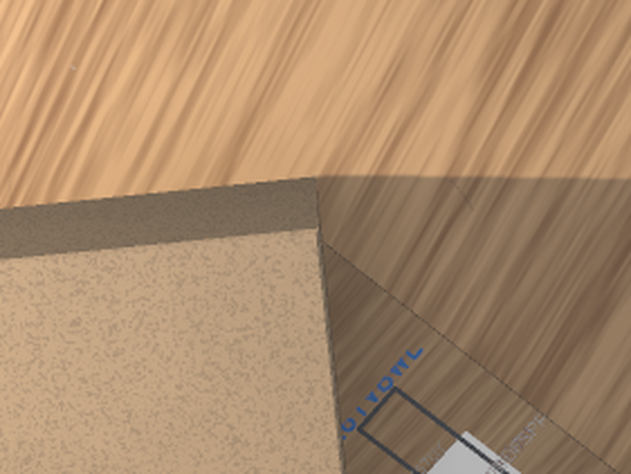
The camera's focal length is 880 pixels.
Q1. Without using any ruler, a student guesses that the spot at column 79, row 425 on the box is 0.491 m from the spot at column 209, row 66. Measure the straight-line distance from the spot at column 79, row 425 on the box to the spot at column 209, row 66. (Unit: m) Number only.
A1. 0.102

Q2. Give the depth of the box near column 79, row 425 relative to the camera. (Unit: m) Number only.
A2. 0.199

